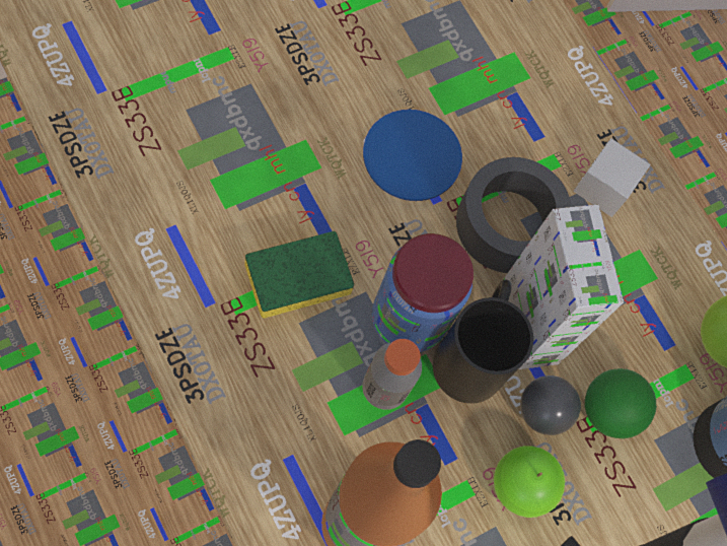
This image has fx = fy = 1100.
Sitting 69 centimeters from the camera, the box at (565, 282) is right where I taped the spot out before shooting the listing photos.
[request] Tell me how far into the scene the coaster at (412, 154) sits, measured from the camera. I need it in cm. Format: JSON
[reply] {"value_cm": 85}
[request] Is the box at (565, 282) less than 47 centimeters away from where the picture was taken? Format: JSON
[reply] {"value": false}
